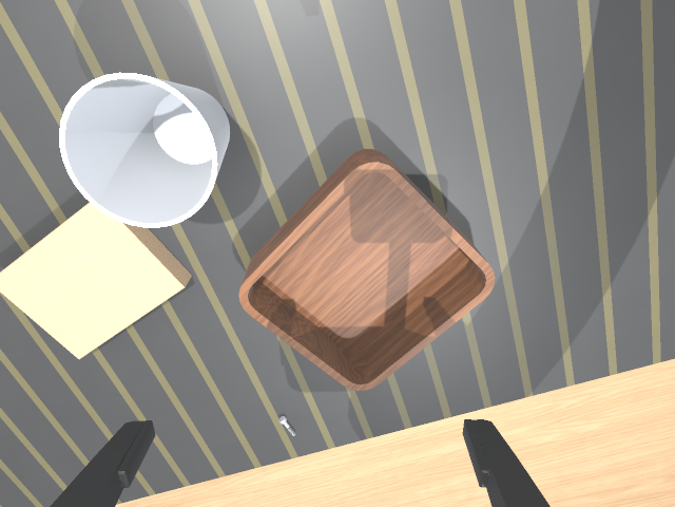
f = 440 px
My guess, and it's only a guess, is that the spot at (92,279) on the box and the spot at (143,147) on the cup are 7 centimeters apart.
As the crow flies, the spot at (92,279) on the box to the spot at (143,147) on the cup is 12 centimeters.
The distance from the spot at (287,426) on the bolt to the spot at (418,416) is 14 centimeters.
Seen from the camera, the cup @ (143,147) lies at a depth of 32 centimeters.
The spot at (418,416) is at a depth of 46 centimeters.
